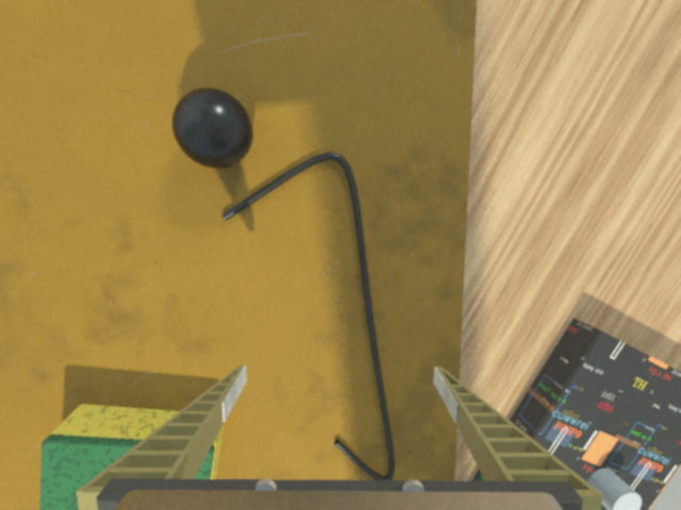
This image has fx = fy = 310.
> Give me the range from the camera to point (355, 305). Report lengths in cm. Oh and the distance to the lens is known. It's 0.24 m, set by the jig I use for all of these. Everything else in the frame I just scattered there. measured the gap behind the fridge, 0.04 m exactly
24
